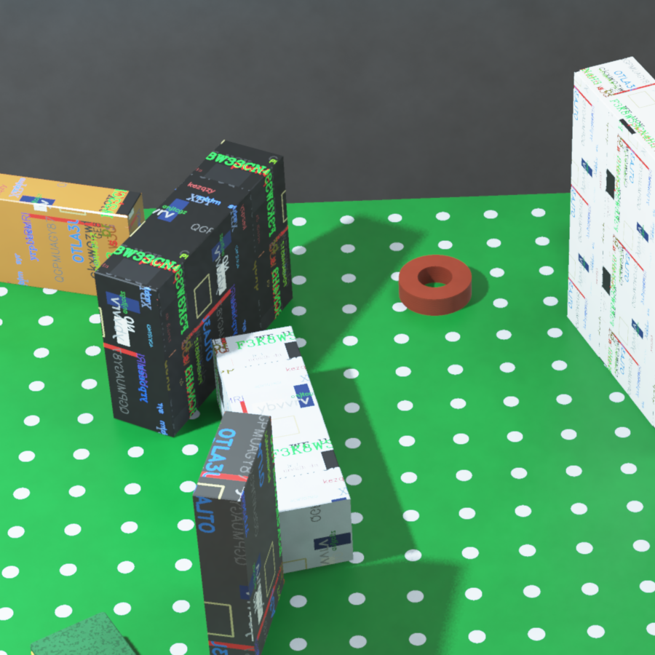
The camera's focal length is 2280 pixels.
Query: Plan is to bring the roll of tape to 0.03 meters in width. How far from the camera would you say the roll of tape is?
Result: It's about 2.06 meters away.
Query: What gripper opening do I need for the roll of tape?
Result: I'd say 0.07 meters.
